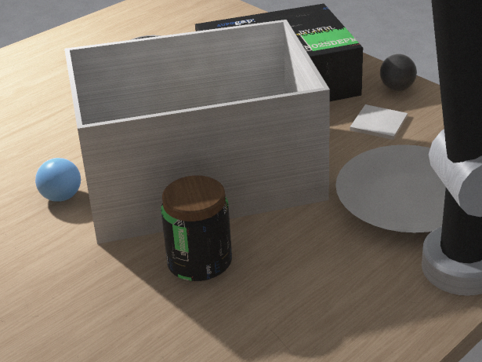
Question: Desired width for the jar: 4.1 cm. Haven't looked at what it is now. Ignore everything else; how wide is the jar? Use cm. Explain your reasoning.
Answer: Depth: about 104.3 cm
Edges: (164, 232), (228, 224)
Apparent span = sqrt((228 - 164)^2 + (232 - 224)^2) = 64 px
Focal length: about 910 px
Real span = depth * apparent span / focal length = 104.3 * 64 / 910 = 7.3 cm
